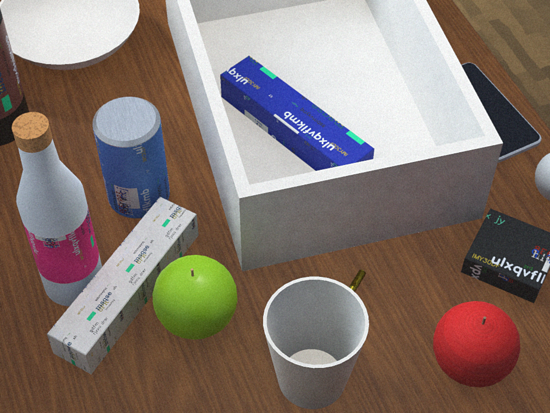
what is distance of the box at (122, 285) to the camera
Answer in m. Around 0.955 metres.
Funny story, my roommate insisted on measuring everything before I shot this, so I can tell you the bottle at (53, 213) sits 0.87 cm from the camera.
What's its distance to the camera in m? Roughly 0.872 metres. The 0.87 cm figure must have the wrong number or unit.
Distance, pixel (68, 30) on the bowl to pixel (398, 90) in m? Around 0.408 metres.
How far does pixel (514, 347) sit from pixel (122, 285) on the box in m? Around 0.368 metres.
